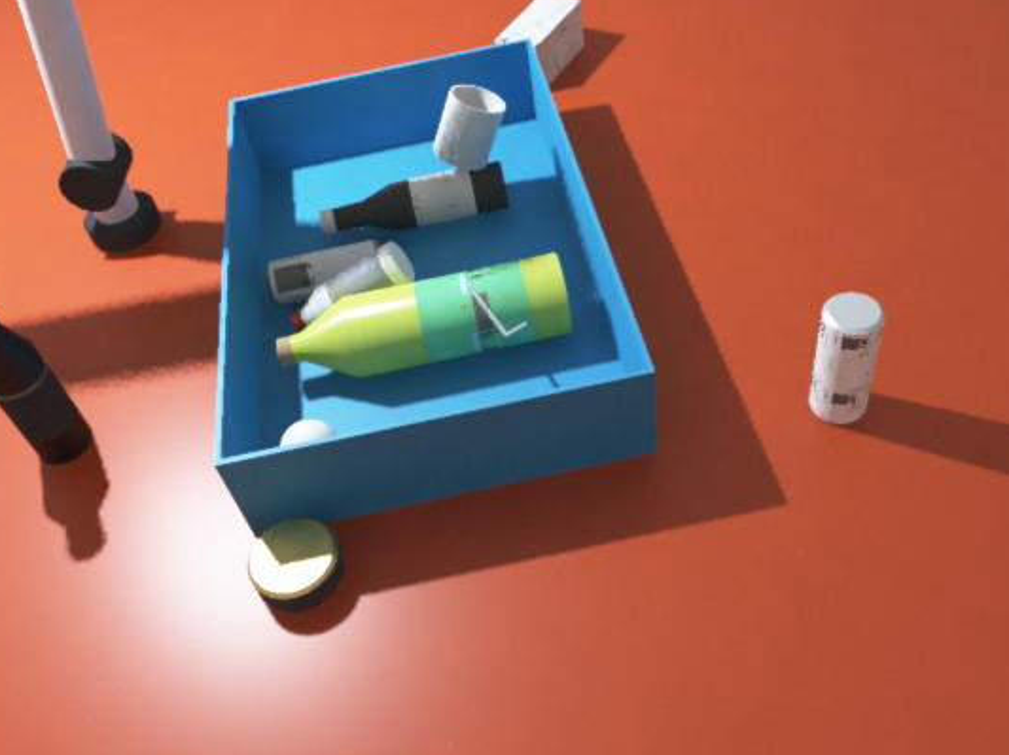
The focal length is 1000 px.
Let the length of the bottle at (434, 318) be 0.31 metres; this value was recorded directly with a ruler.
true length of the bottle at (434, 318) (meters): 0.31
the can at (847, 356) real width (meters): 0.05
